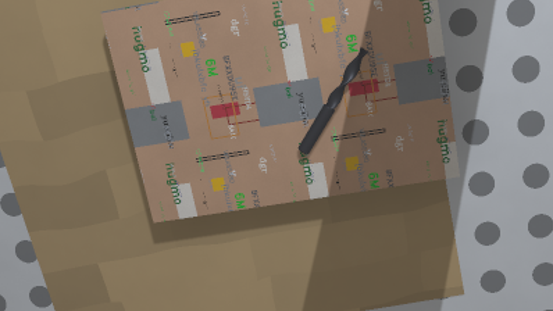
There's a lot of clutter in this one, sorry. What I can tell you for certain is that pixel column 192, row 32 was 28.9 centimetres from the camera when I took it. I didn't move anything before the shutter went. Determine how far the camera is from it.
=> 28.9 centimetres
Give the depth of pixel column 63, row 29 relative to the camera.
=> 31.4 centimetres
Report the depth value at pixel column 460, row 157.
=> 30.6 centimetres
